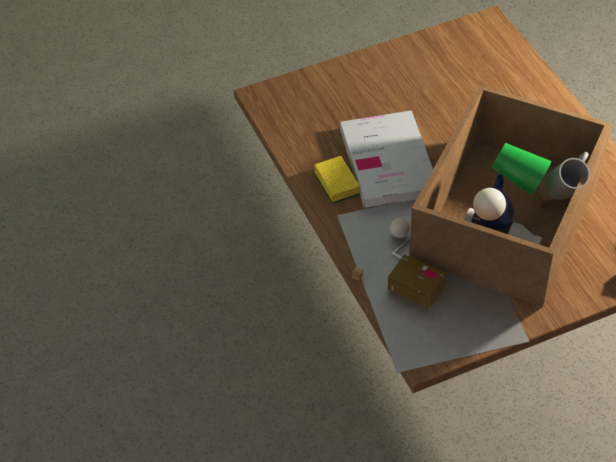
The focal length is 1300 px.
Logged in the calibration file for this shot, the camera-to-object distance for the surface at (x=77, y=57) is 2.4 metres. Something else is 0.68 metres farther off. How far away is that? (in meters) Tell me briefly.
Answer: That would be 3.08 metres.
